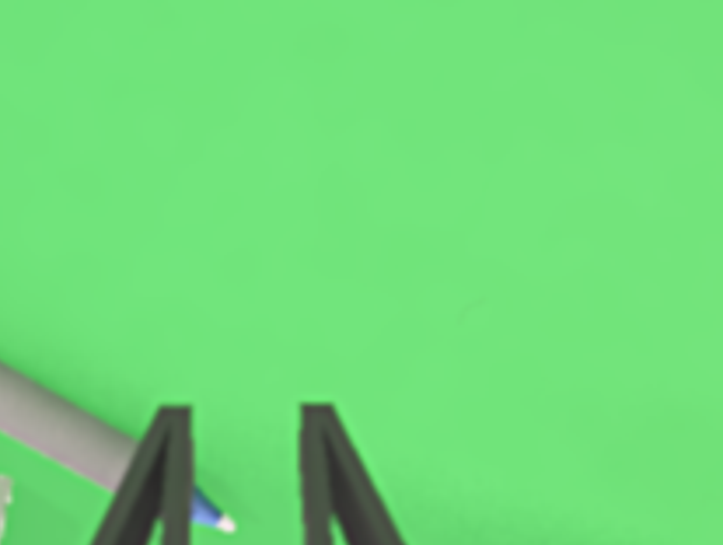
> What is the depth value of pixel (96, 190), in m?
About 0.157 m
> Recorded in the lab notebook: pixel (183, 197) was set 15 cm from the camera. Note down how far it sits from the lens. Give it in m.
0.15 m
